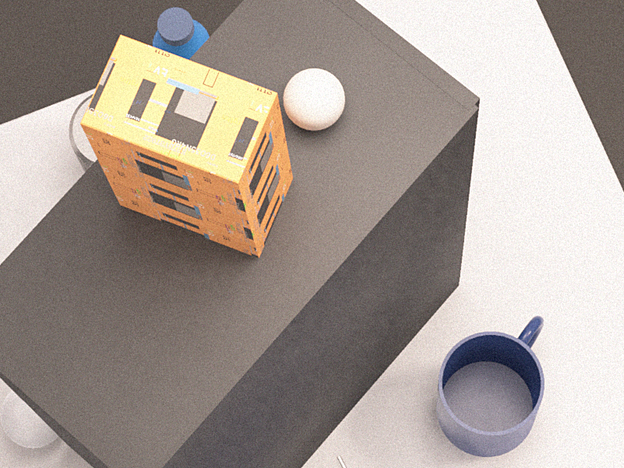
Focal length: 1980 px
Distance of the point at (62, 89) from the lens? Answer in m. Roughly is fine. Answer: 2.7
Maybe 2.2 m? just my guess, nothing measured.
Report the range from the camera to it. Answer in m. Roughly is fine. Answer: 2.7
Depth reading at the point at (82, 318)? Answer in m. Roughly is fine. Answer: 1.3
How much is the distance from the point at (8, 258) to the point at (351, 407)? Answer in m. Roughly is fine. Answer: 0.5
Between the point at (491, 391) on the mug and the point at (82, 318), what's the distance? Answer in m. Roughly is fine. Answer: 0.6
